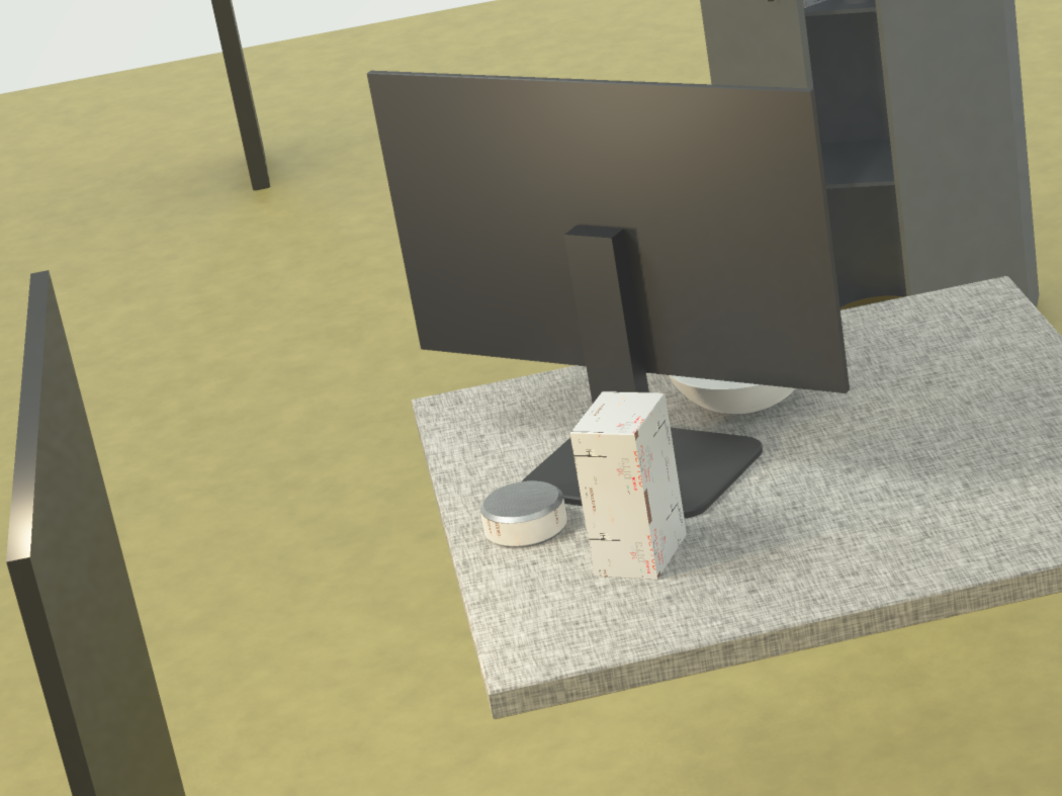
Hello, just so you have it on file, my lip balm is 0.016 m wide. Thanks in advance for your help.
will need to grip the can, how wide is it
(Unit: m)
0.08 m
